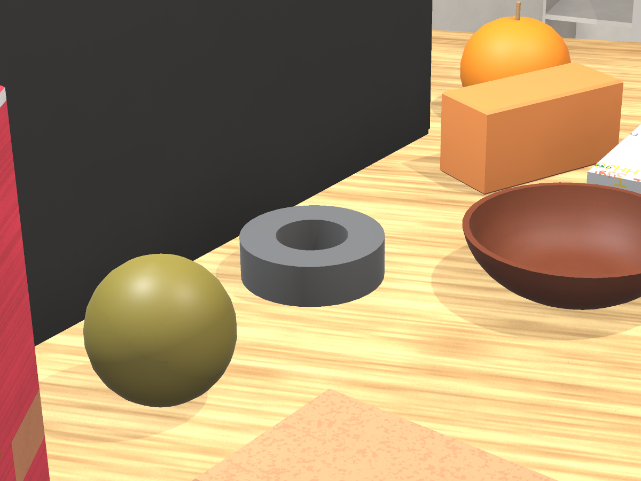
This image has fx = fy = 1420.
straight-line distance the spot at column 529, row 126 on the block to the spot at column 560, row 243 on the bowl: 8.6 cm.
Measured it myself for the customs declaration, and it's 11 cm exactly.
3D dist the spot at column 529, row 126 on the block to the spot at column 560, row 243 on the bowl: 11 cm.
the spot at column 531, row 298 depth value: 74.5 cm.
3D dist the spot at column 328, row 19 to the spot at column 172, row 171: 15.5 cm.
